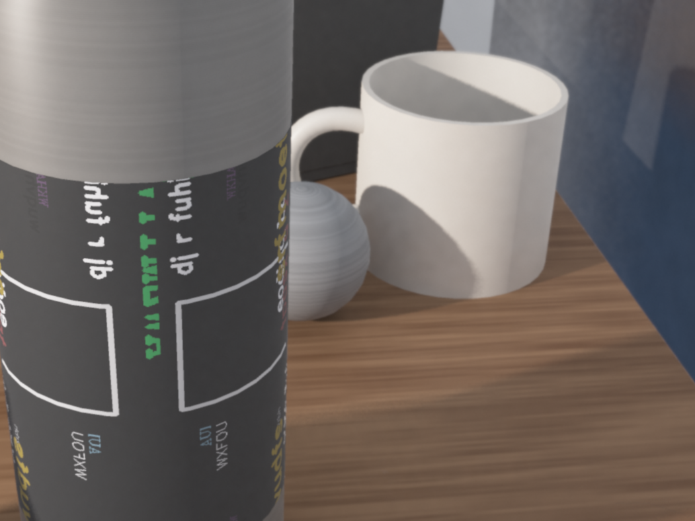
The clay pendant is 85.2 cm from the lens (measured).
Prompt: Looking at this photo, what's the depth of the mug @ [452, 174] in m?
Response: 0.482 m

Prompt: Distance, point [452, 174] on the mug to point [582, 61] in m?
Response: 0.357 m

